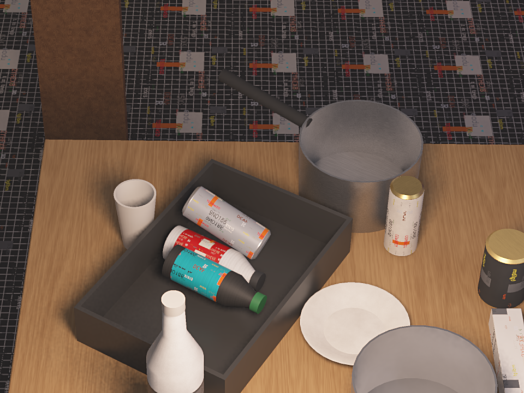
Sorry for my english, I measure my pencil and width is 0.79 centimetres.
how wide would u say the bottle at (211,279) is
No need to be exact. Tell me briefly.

I'd put it at 5 centimetres.

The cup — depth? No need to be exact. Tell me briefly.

About 232 centimetres from the camera.

